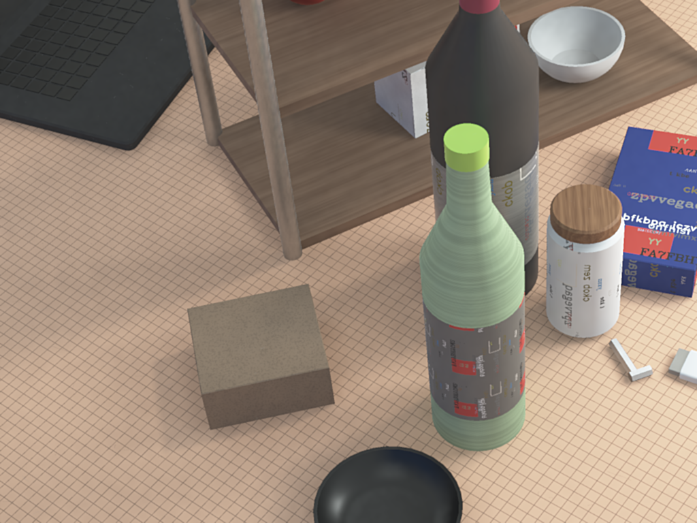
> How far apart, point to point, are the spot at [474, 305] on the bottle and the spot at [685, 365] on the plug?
Approximately 24.9 centimeters.
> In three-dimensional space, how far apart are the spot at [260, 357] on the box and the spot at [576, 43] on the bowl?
Approximately 50.9 centimeters.
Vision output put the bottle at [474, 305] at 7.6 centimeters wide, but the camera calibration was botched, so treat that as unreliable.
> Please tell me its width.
Approximately 7.3 centimeters.
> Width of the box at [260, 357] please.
Approximately 10.5 centimeters.
